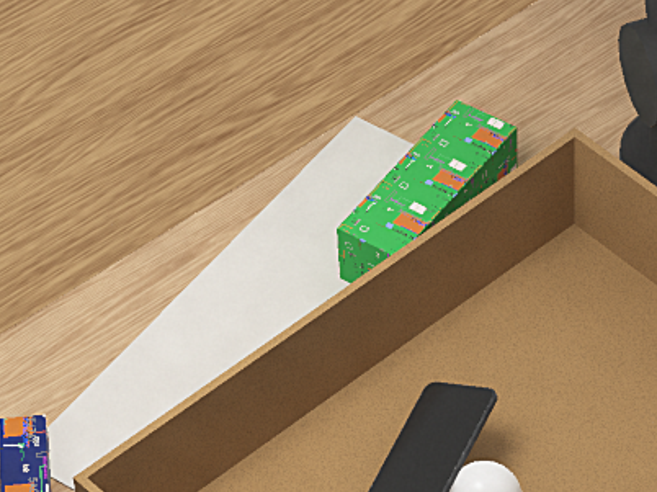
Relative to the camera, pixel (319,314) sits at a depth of 3.34 m.
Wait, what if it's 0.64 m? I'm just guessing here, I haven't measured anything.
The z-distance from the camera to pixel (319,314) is 3.34 m.
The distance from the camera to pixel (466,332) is 3.47 m.
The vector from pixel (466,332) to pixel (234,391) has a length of 0.27 m.
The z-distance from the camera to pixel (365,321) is 3.39 m.
